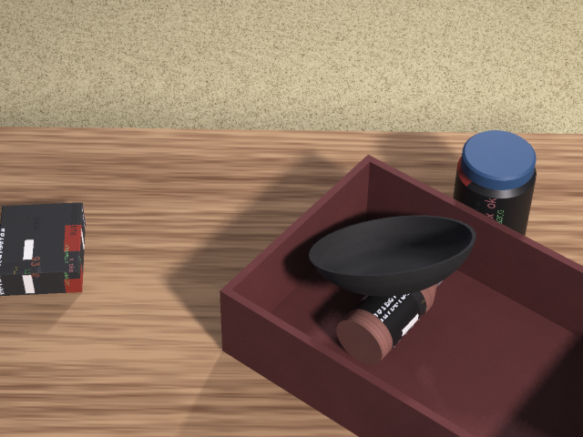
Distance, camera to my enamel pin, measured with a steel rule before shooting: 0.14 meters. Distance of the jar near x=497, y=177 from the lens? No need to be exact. Maybe 1.12 meters.
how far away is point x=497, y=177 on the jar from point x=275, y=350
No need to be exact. It's about 0.23 meters.
